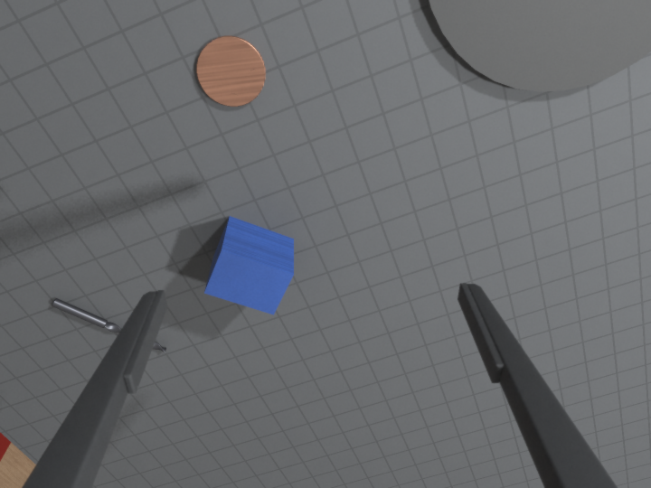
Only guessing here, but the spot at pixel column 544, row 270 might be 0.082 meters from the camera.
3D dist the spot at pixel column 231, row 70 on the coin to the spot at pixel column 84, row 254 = 0.102 meters
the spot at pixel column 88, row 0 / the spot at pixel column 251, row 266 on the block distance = 0.104 meters
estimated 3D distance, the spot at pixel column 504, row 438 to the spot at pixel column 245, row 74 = 0.243 meters
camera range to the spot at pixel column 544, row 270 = 0.232 meters
